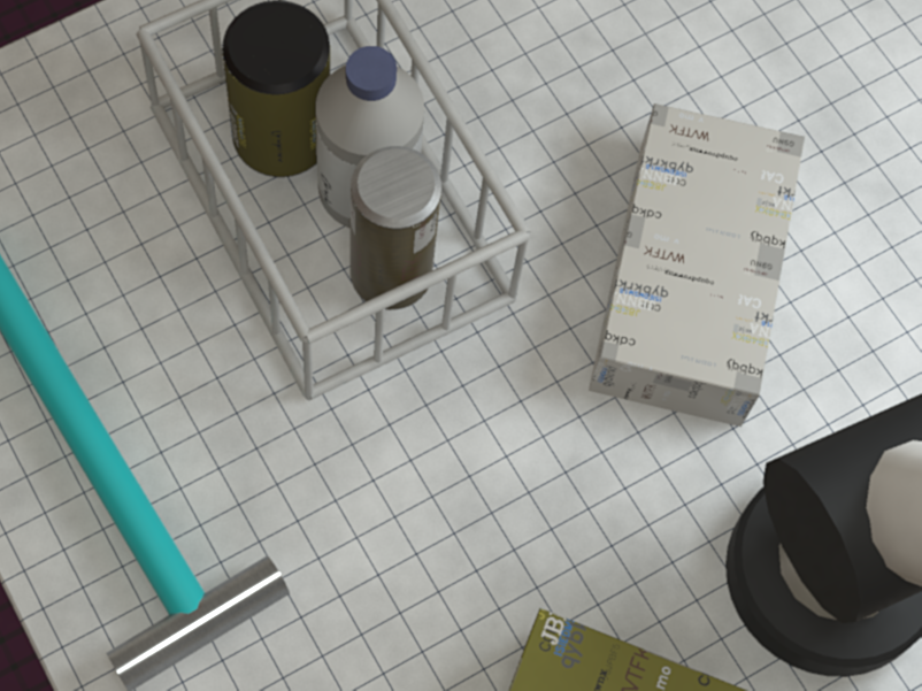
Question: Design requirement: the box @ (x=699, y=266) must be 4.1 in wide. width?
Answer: Looks like 3.9 in.

